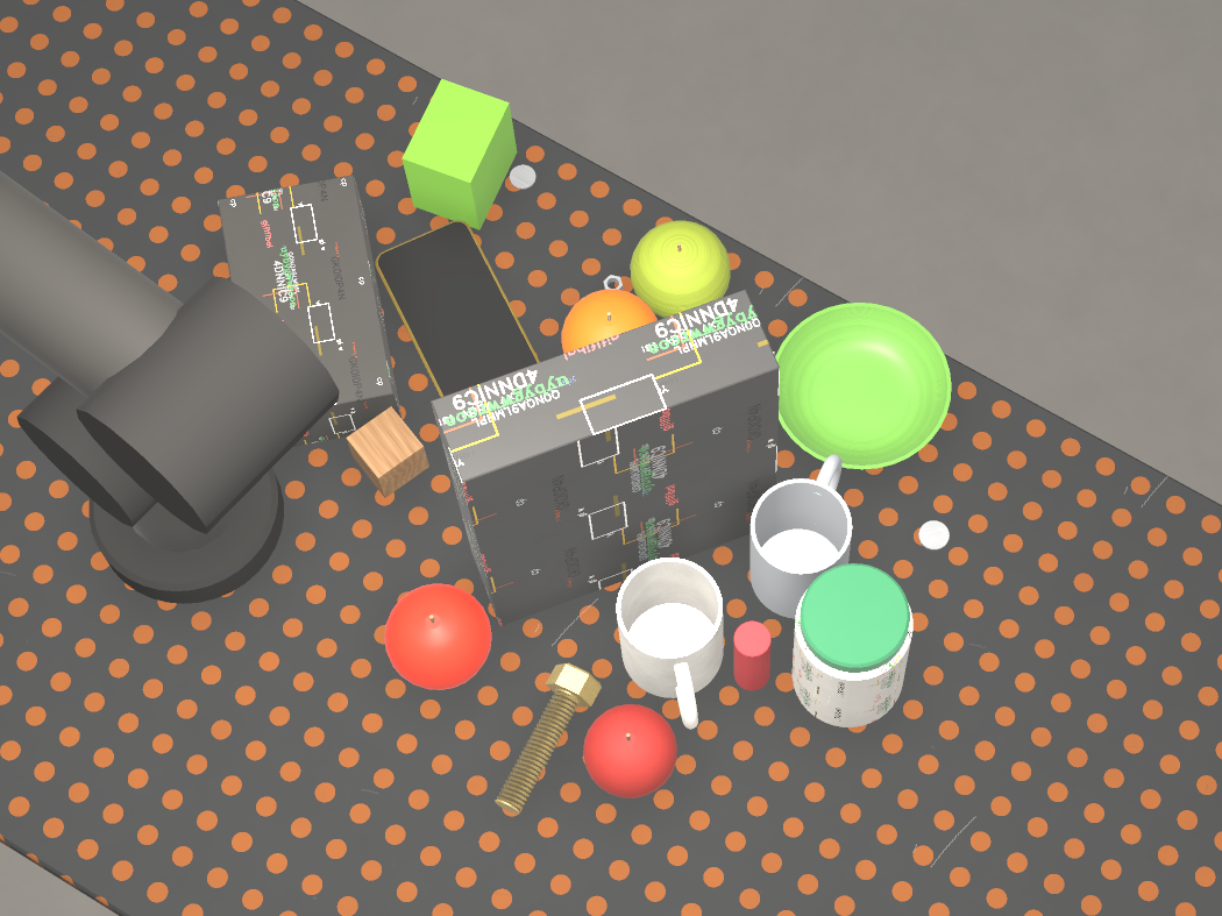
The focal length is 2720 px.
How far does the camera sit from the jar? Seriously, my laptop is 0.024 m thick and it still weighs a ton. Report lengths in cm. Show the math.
Real size ≈ 7.7 cm
Edges: (793, 641), (908, 649)
Apparent size = √((908 - 793)² + (649 - 641)²) = 115 px
Distance from the camera = focal length × real size / apparent size = 2720 × 7.7 / 115 = 182.1 cm
